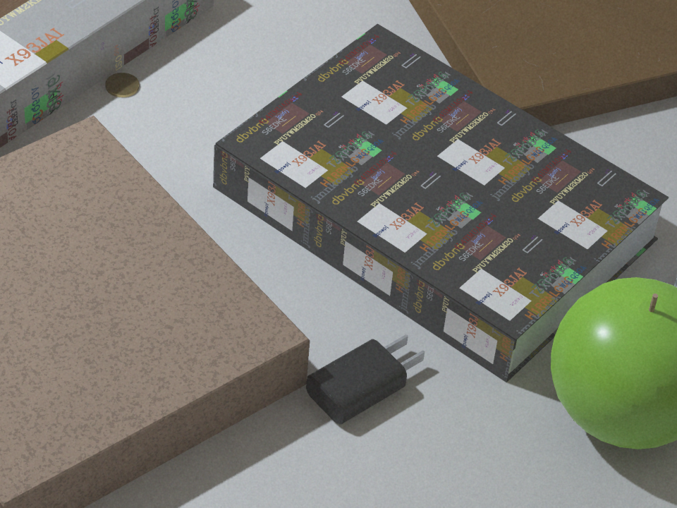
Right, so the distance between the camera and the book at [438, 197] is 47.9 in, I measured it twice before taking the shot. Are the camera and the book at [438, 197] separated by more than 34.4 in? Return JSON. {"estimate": true}
